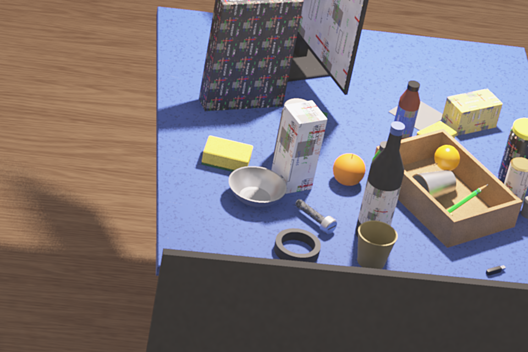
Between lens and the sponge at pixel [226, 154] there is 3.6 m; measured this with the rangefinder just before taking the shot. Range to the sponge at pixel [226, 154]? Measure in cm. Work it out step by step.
Depth = 360.0 cm (given)
So the depth is 360.0 cm.
